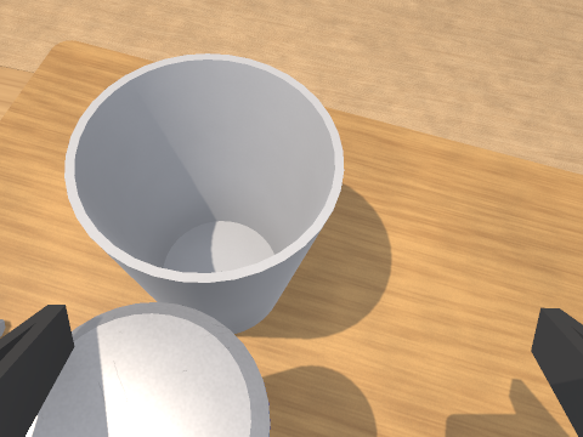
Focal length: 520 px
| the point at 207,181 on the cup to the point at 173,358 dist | 0.144 m |
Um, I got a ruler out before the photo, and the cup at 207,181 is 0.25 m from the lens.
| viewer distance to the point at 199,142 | 0.228 m |
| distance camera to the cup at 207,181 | 0.25 m |
